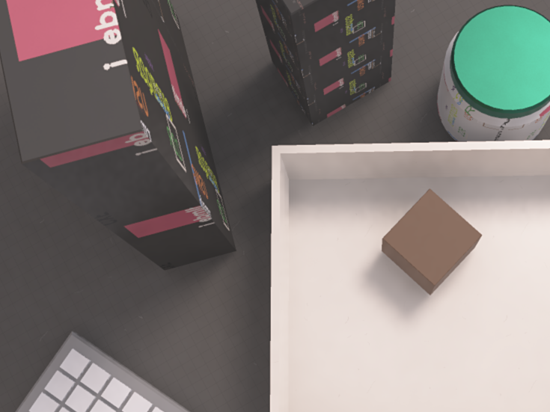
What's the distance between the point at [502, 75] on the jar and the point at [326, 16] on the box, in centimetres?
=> Roughly 14.1 cm in a straight line.
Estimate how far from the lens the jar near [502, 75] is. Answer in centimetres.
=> 62.7 cm or so.
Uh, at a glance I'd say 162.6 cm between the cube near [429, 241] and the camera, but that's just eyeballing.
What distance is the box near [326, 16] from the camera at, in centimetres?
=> Its depth is about 56 cm.
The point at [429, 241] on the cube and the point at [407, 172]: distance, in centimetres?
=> Looks like 7 cm.
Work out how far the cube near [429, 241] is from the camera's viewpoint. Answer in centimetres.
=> The depth is 64.9 cm.
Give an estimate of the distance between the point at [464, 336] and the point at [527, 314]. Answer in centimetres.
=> 4.9 cm
